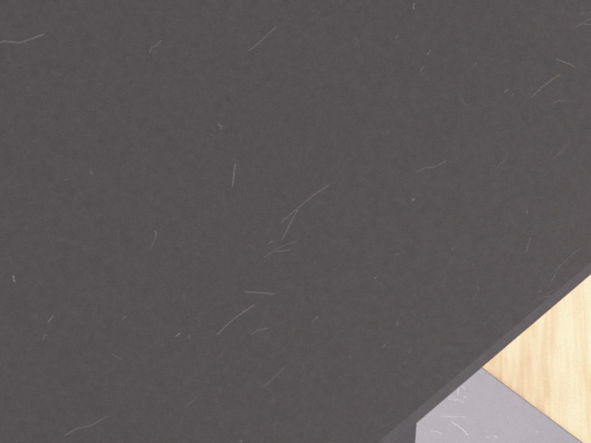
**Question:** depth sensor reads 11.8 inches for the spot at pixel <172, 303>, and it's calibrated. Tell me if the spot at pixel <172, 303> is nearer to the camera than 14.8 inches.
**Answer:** yes

